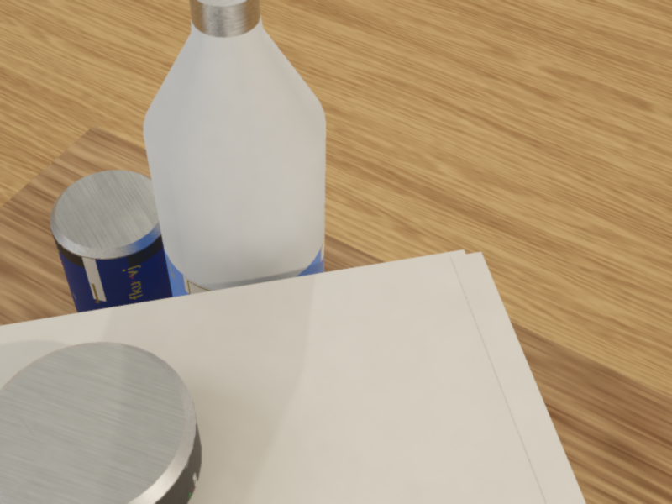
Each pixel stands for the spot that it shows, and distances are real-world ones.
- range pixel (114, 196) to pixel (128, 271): 0.05 m
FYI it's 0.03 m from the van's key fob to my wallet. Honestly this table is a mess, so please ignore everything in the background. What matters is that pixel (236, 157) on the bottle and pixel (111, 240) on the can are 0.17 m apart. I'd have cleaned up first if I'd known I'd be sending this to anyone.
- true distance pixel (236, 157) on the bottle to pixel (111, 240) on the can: 0.17 m
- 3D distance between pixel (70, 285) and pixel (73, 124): 1.1 m
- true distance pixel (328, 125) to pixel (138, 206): 1.09 m
